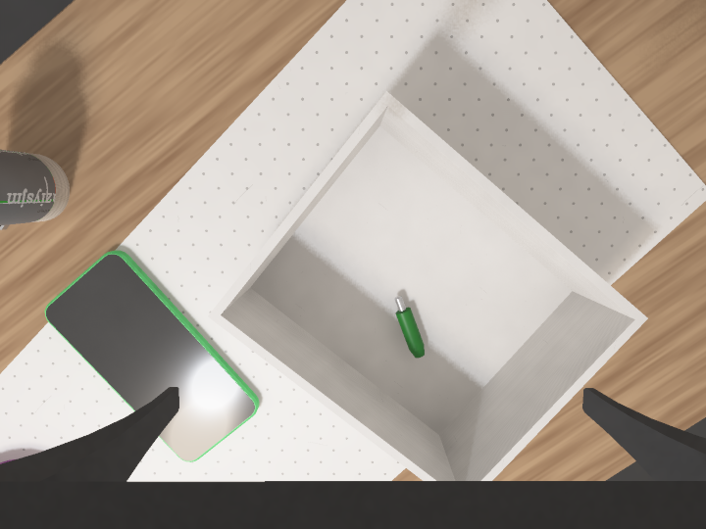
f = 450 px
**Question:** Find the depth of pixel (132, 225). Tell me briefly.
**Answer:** Pixel (132, 225) sits 0.32m from the camera.

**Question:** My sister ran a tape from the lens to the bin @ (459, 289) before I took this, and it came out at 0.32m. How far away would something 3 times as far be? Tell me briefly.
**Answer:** That would be 0.96m.

